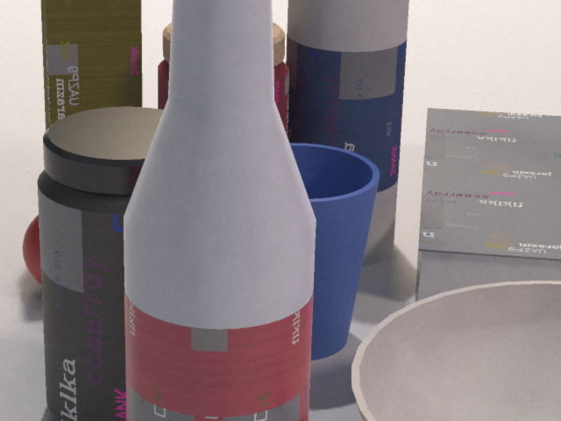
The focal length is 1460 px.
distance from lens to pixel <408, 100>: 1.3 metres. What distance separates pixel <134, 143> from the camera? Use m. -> 0.725 metres
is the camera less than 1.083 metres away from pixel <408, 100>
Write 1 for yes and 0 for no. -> 0
